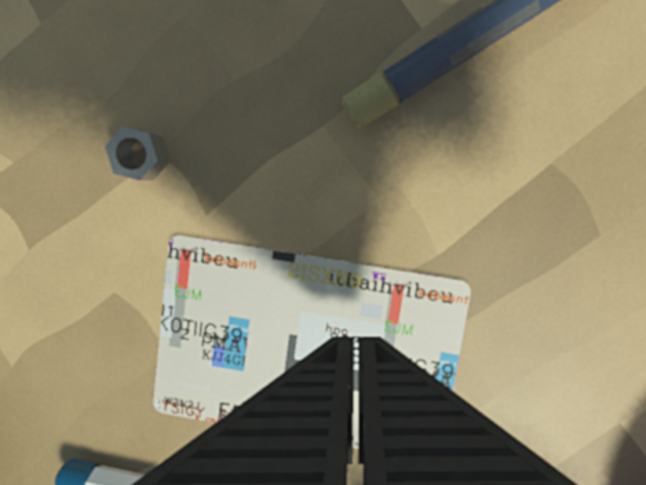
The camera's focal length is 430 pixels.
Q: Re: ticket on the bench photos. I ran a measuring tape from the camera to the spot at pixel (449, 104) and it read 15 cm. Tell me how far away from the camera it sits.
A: The depth is 15 cm.
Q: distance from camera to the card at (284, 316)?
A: 17 cm.
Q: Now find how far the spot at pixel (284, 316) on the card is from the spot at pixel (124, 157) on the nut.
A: I get 8 cm.
